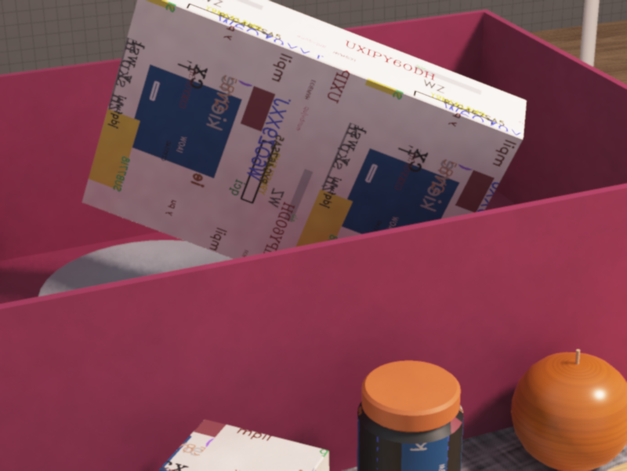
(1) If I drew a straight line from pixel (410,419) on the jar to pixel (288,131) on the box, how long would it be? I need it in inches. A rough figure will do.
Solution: Going straight from pixel (410,419) on the jar to pixel (288,131) on the box covers 10 in.
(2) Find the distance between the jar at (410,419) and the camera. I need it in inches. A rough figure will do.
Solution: Measured from the camera, the jar at (410,419) is 30 in away.
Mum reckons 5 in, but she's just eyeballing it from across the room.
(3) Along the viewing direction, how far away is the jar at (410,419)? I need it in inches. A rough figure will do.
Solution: The camera depth at the jar at (410,419) is 30 in.
